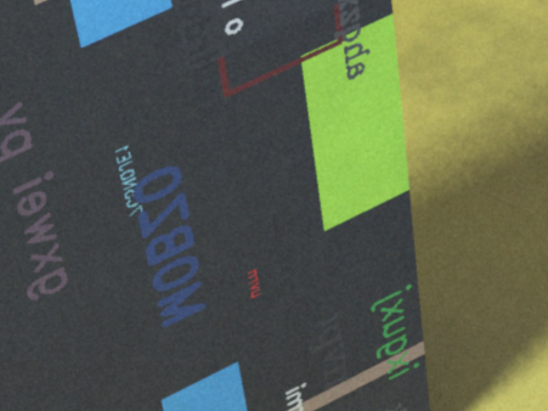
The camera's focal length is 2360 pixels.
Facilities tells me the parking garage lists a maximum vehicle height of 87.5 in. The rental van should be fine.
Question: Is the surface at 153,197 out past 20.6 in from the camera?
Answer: No

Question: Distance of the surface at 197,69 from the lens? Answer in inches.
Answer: Approximately 14.8 in.

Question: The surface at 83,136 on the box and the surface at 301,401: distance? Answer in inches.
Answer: Straight line: 3.7 in.

